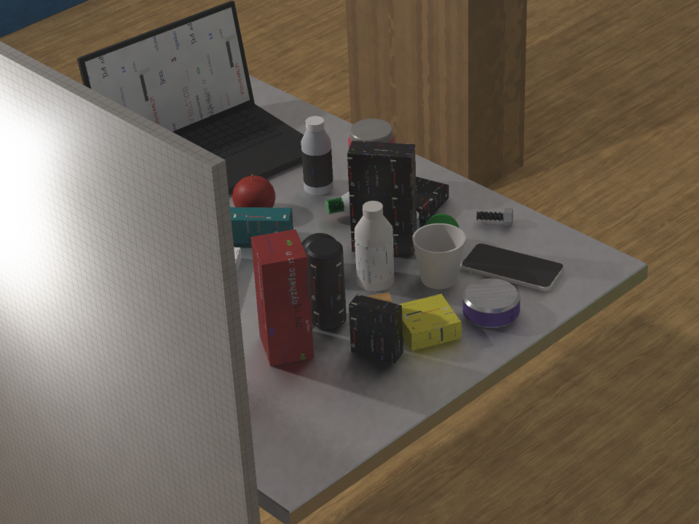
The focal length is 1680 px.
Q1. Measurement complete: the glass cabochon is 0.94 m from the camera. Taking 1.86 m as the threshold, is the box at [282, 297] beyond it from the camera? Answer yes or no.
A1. Yes

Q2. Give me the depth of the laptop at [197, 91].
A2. 2.95 m

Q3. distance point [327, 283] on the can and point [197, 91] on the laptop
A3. 0.66 m

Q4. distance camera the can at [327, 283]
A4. 2.43 m

